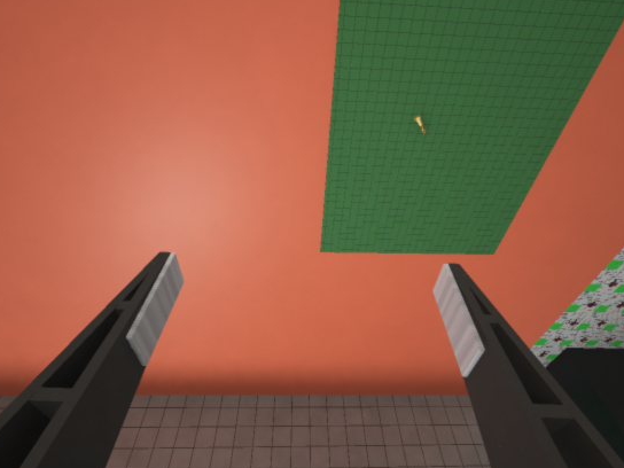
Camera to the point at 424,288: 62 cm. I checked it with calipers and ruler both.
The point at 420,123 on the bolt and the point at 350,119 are 9 cm apart.
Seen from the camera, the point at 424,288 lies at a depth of 62 cm.
